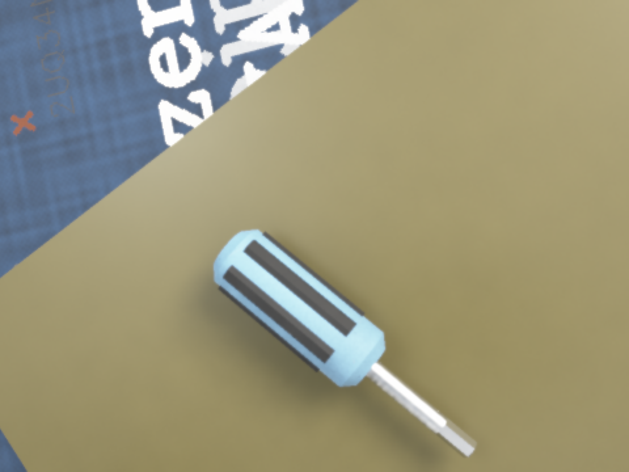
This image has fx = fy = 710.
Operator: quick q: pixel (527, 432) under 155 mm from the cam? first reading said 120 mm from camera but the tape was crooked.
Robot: no
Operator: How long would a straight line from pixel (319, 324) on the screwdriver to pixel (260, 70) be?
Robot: approx. 77 mm
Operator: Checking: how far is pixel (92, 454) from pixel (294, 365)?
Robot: approx. 68 mm
